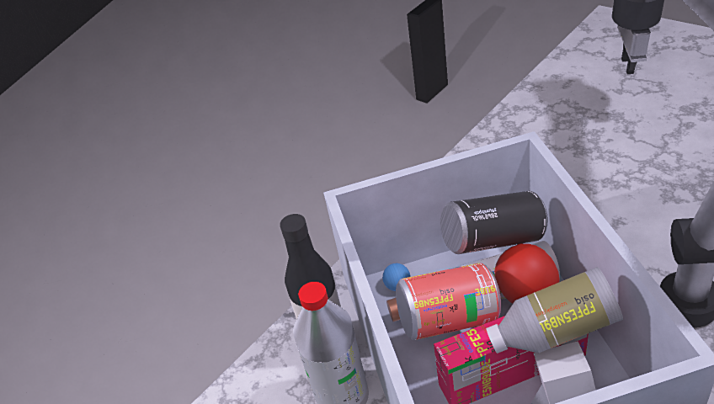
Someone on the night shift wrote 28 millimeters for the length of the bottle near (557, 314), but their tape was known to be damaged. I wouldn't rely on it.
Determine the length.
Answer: Probably 140 millimeters.
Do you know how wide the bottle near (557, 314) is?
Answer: Close to 61 millimeters.
